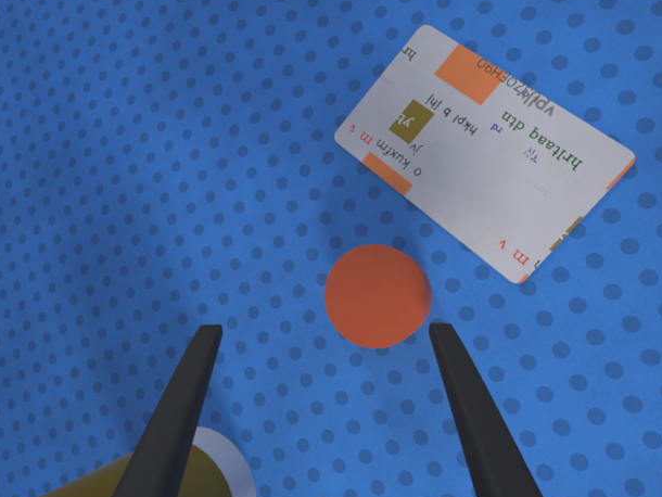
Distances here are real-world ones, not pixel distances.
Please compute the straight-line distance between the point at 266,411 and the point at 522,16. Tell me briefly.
Around 170 mm.
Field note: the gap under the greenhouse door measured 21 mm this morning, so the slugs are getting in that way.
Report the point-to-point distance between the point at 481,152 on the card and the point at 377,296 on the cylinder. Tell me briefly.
About 62 mm.
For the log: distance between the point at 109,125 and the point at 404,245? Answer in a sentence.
I get 152 mm.
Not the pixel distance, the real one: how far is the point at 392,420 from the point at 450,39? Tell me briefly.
~137 mm
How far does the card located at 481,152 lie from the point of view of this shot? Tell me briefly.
Close to 147 mm.
